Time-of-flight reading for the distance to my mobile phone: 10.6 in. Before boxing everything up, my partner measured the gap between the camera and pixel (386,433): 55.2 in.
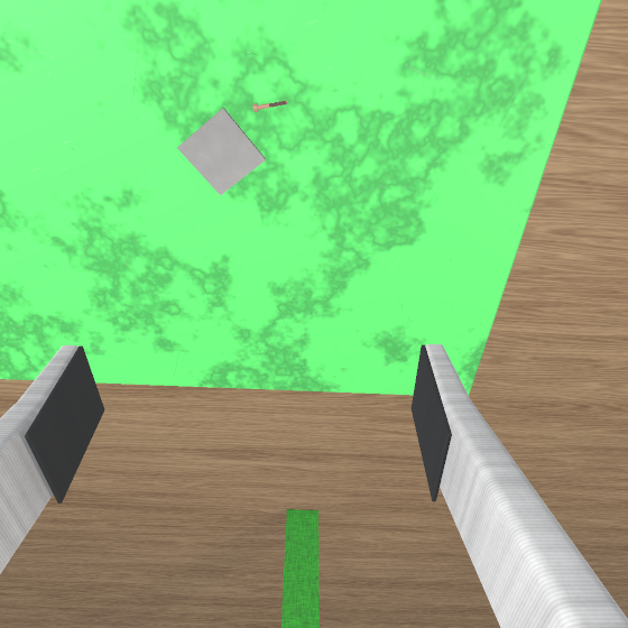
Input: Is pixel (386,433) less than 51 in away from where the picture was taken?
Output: No.
